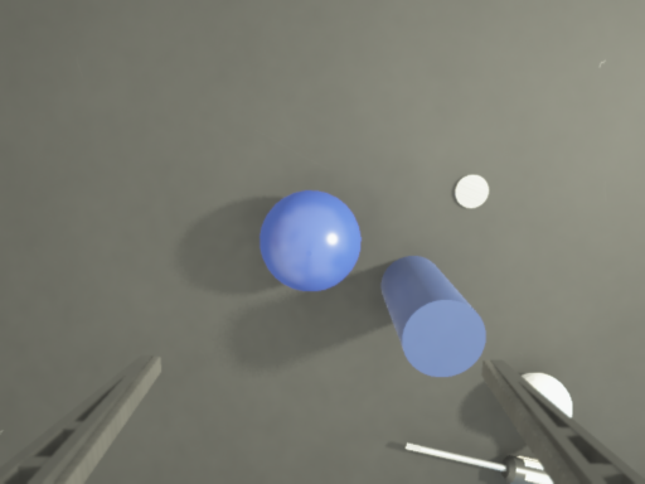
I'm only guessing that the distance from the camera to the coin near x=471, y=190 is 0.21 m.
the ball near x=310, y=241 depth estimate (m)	0.23
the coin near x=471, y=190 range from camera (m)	0.28
